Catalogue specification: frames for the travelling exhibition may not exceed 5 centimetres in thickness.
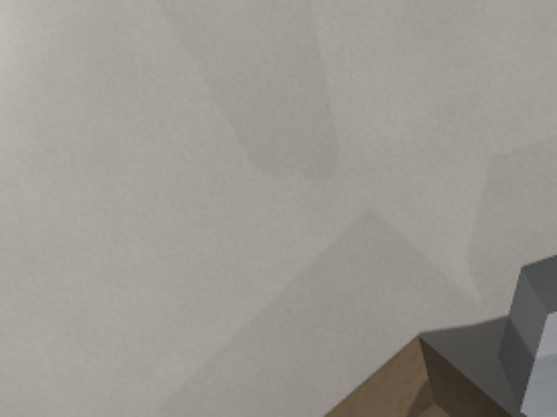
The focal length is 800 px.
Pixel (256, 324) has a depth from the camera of 15 centimetres.
